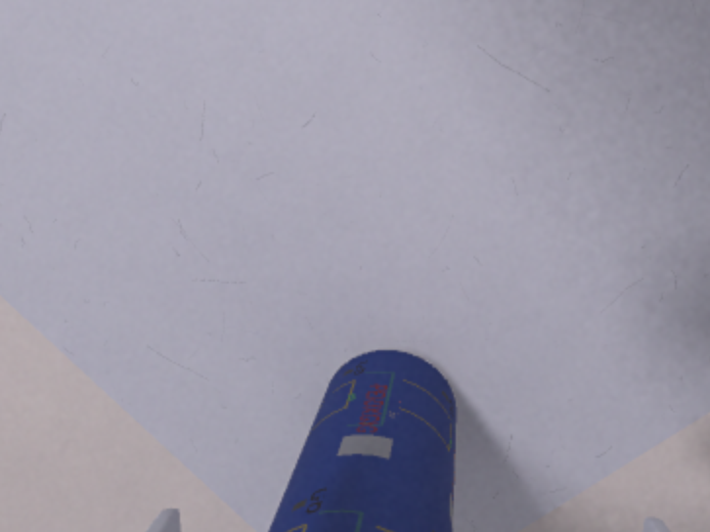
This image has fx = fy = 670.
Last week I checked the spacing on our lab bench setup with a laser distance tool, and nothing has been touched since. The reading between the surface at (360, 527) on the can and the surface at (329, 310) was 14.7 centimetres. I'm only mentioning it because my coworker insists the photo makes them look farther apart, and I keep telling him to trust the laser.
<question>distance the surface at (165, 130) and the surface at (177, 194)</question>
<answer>Roughly 3.2 centimetres.</answer>
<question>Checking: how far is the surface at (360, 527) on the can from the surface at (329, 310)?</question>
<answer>14.7 centimetres.</answer>
